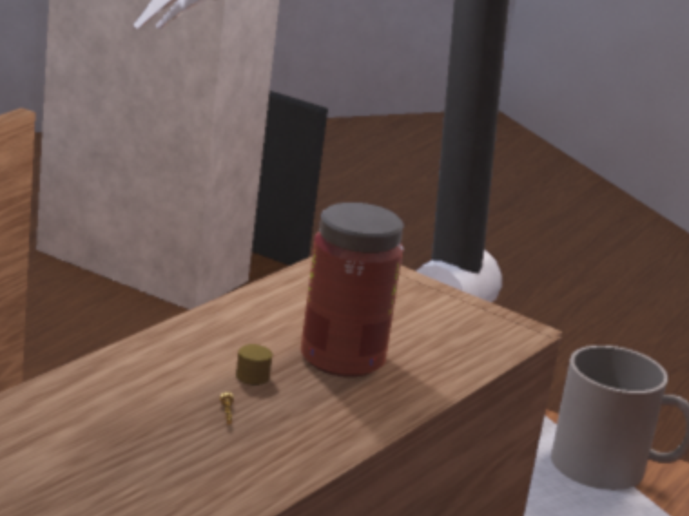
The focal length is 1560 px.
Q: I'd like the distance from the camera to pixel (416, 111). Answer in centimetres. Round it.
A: 501 centimetres.
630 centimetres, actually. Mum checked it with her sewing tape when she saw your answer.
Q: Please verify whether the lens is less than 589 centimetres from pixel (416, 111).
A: No.
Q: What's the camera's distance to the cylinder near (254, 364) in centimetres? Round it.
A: 137 centimetres.
